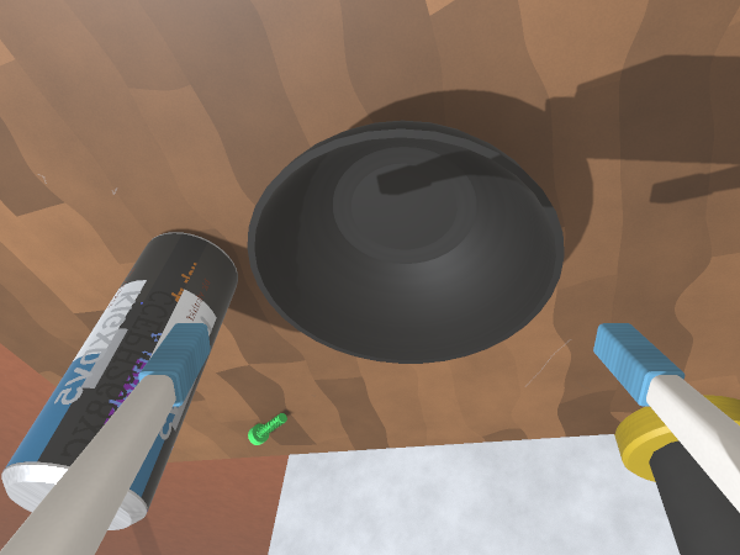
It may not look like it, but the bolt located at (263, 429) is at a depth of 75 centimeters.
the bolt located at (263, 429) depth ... 75 centimeters
